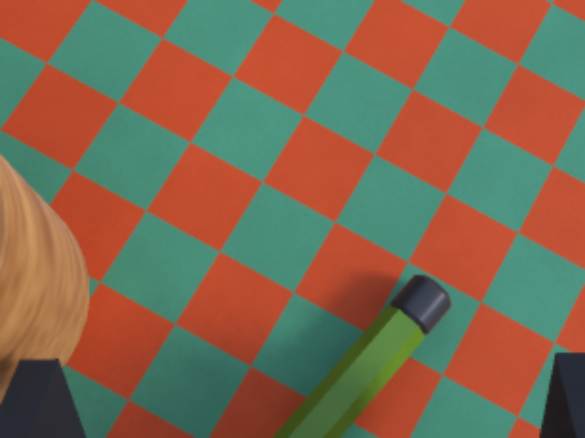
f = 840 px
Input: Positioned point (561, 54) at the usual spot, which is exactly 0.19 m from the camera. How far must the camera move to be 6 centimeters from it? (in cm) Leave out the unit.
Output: 13
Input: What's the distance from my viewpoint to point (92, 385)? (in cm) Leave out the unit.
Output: 16.9
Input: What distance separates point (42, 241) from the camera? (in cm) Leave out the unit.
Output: 14.5
